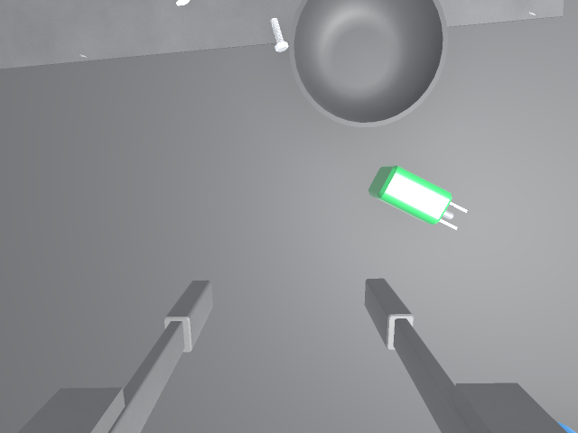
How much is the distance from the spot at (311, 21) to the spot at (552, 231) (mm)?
228 mm
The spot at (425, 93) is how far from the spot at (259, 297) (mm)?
183 mm
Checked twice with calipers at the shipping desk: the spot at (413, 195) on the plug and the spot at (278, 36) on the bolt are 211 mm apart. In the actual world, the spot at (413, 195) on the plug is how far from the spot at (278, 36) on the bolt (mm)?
211 mm
